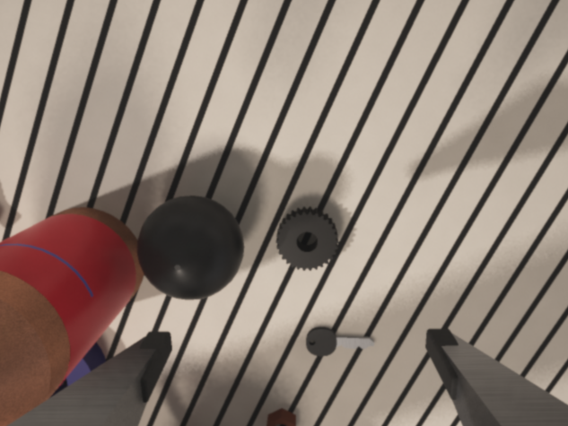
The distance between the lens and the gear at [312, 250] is 0.264 m.
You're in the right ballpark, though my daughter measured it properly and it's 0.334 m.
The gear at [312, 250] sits 0.334 m from the camera.
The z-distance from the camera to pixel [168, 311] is 0.371 m.
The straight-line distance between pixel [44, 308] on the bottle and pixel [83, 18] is 0.197 m.
